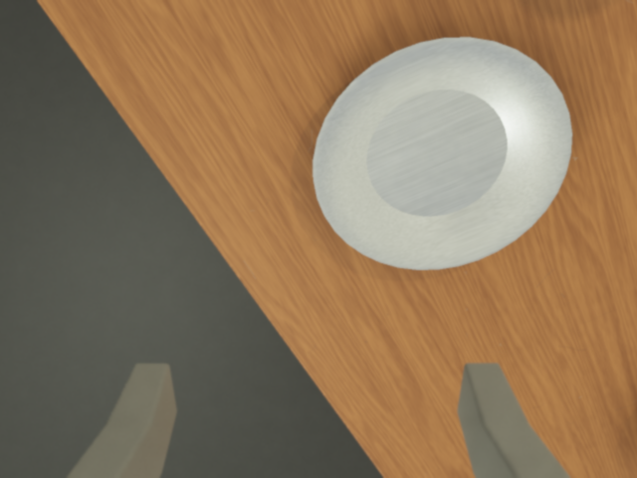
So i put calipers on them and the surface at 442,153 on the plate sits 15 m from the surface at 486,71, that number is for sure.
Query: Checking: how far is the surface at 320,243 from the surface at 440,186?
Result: 0.091 m
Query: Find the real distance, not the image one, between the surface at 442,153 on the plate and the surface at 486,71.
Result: I think there's been a mix-up: it looks like 0.059 m, not 15 m.
